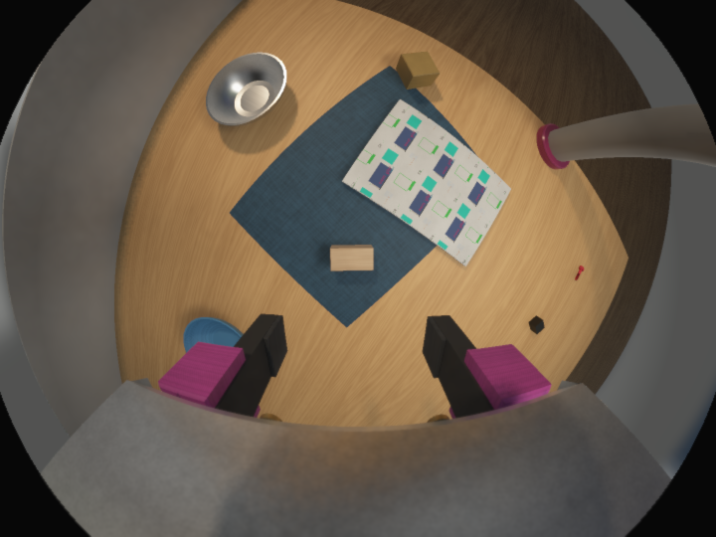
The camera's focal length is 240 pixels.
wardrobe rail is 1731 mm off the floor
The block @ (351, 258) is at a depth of 307 mm.
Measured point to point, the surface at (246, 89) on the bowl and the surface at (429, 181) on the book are 318 mm apart.
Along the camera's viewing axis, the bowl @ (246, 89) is 263 mm out.
